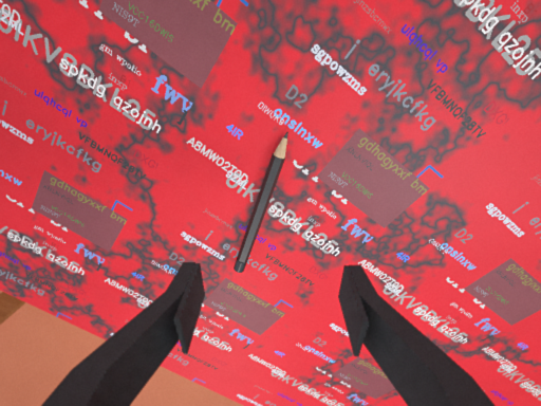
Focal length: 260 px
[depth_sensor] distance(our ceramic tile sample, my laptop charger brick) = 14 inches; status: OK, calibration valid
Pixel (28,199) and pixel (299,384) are 14 inches apart.
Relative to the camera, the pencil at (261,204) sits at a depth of 8 inches.
